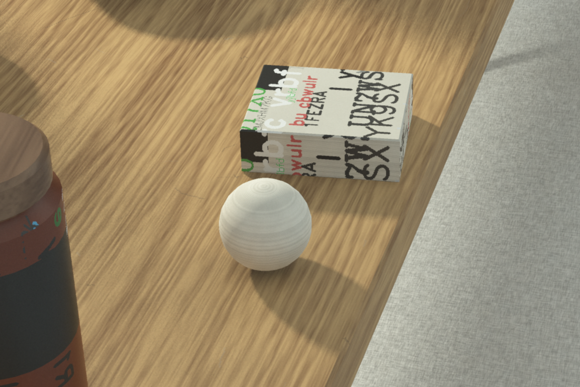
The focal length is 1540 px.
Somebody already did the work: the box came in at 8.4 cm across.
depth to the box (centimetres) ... 77.7
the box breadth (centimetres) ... 8.4
